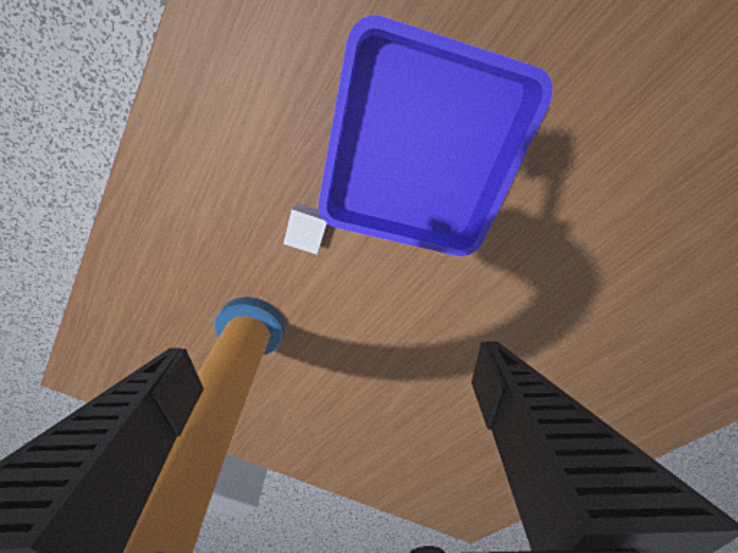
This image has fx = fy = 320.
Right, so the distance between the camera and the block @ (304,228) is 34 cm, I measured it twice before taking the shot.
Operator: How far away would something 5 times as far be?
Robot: 170 cm
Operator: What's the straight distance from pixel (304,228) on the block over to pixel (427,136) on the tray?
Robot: about 15.7 cm
